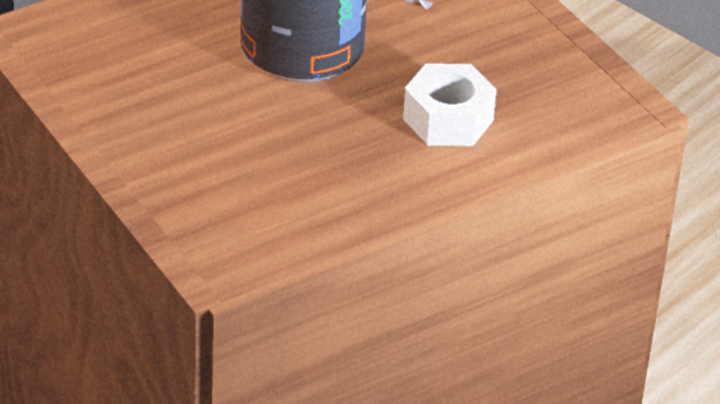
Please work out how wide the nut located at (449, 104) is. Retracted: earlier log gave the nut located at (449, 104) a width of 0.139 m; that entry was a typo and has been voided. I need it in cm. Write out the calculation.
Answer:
Distance ≈ 106.1 cm
Endpoints: (404, 101), (492, 107)
Span in pixels = sqrt((492 - 404)^2 + (107 - 101)^2) = 88 px
Focal length ≈ 2590 px
Real span = distance * span in pixels / focal length = 106.1 * 88 / 2590 = 3.6 cm
